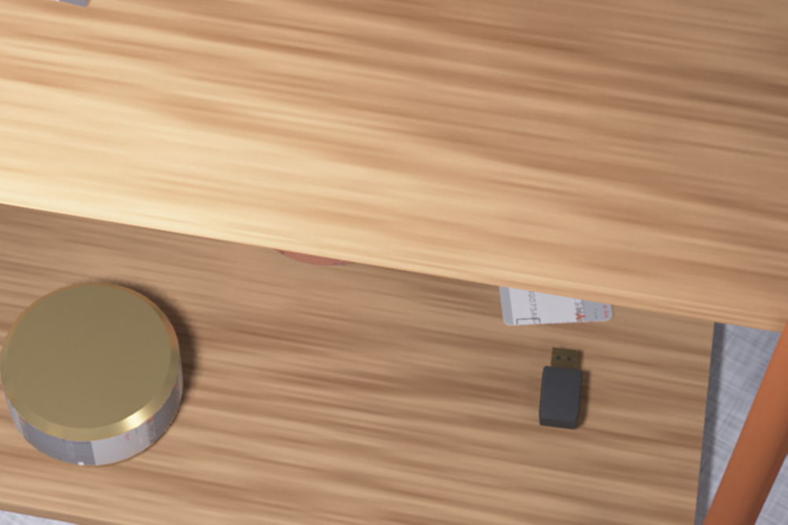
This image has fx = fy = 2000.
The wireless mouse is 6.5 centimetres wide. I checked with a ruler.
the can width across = 8.3 centimetres.
